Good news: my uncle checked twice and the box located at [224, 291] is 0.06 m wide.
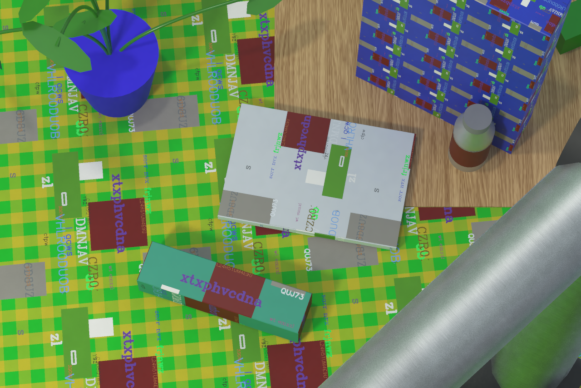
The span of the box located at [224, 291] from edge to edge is 0.06 m.
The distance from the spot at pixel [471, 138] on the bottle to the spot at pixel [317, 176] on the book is 0.2 m.
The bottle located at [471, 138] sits 2.09 m from the camera.
